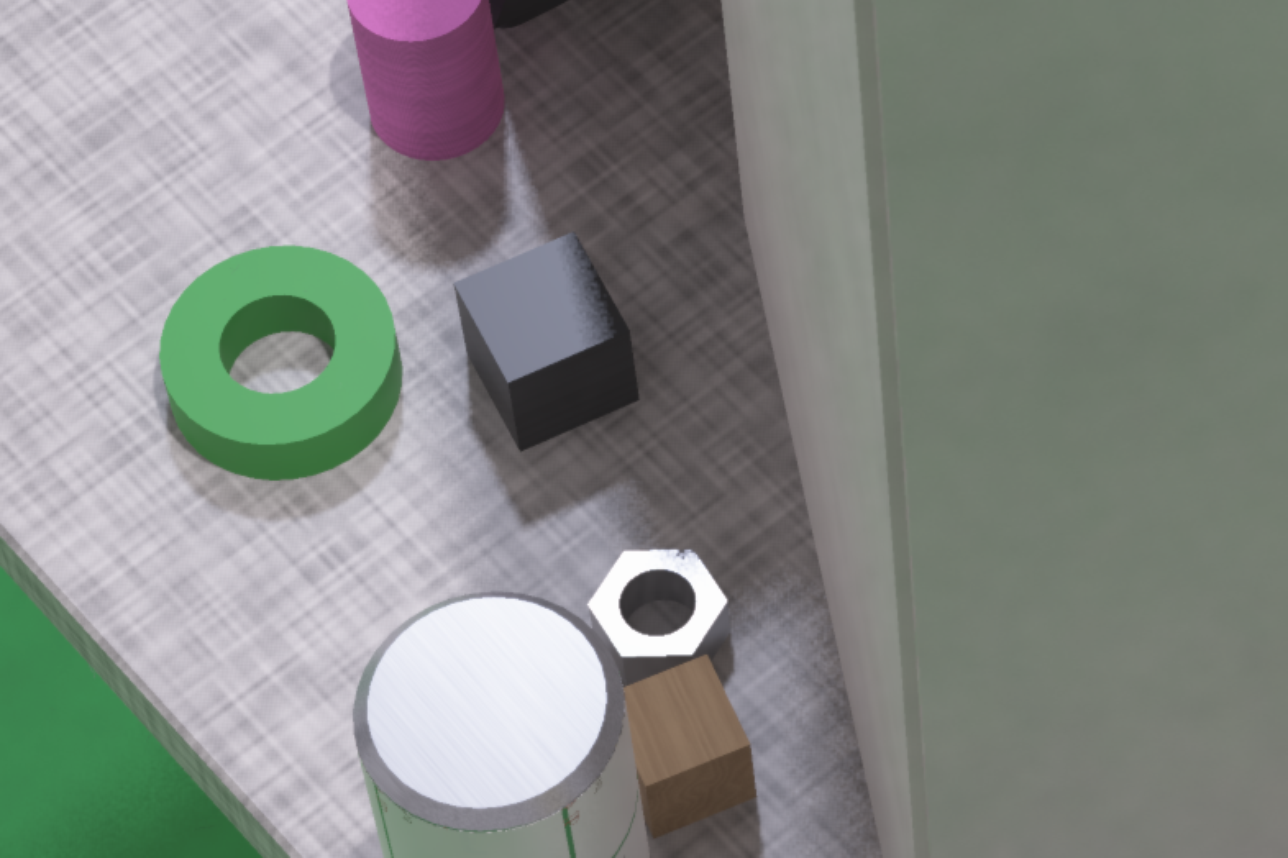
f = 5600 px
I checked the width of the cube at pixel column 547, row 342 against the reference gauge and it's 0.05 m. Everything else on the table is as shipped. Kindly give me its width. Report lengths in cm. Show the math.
True size ≈ 5.0 cm (your figure)
Answer: 5.0 cm
